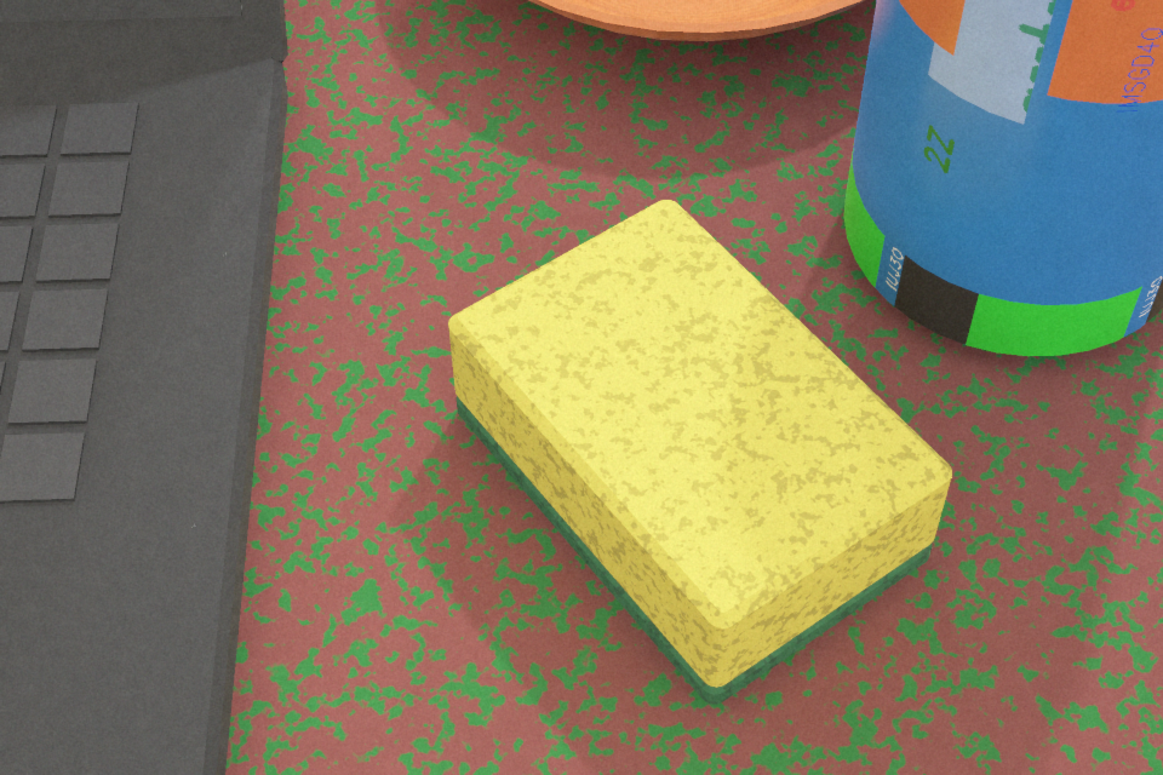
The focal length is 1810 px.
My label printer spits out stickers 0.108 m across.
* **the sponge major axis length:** 0.092 m
